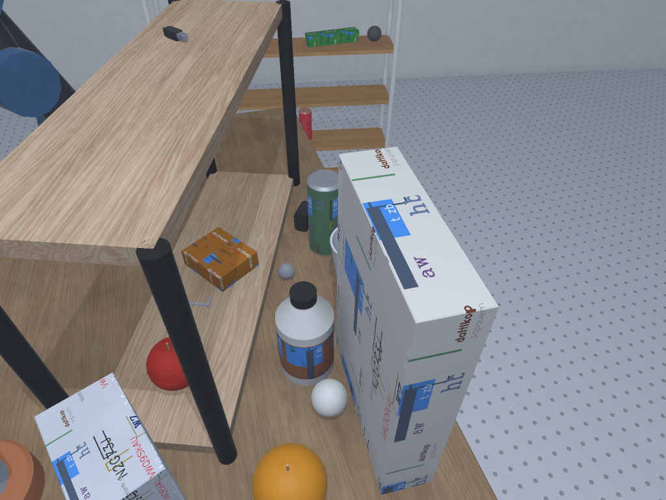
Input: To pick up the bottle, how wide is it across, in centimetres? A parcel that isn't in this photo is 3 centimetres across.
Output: 6.5 cm.
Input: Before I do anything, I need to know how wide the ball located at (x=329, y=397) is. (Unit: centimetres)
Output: 4.1 cm.
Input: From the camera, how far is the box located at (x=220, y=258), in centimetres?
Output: 68.2 cm.
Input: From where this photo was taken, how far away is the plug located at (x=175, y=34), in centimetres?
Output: 56 cm.
